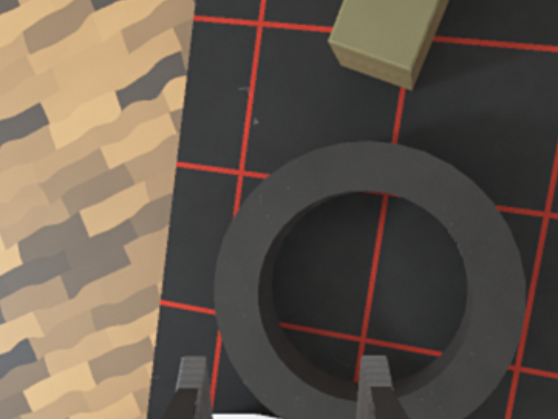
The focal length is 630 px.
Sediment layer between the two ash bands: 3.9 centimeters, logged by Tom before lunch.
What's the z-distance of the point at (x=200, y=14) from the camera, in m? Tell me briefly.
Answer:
0.26 m, roughly.
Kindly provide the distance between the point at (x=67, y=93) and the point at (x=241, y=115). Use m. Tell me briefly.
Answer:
Around 0.079 m, point to point.
